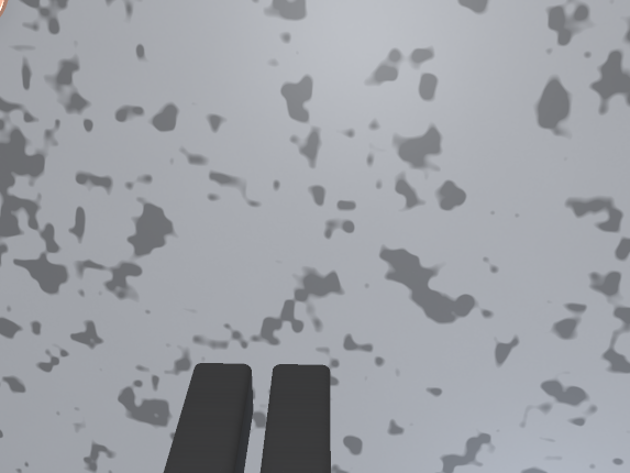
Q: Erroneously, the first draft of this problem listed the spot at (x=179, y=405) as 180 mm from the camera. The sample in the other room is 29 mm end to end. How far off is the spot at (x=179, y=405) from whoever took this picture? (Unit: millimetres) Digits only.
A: 194
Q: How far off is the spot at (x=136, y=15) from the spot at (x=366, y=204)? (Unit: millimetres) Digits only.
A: 73
